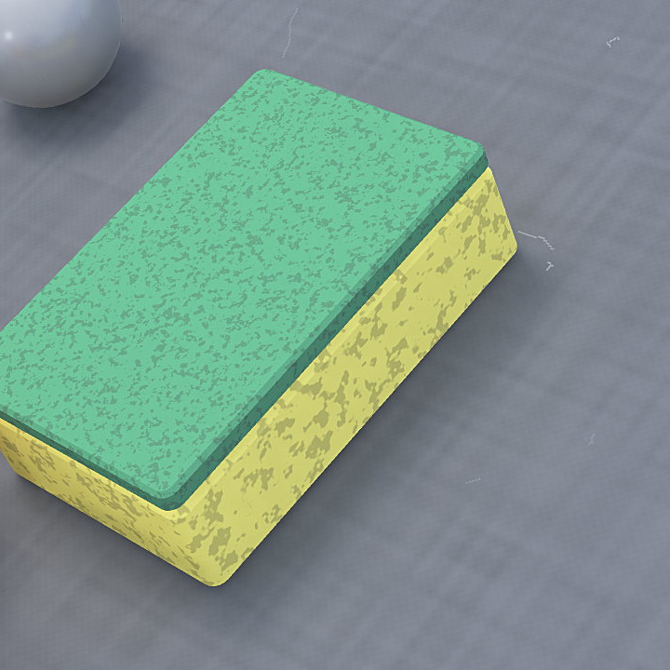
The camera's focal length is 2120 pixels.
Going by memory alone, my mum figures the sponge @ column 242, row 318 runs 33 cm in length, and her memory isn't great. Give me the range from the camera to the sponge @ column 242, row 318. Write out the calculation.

Real size ≈ 11.0 cm
Edge pixels: (69, 504), (408, 118)
Size in the image = √((408 - 69)² + (504 - 118)²) = 514 px
Distance from the camera = focal length · real size / size in the image = 2120 · 11.0 / 514 = 45.4 cm
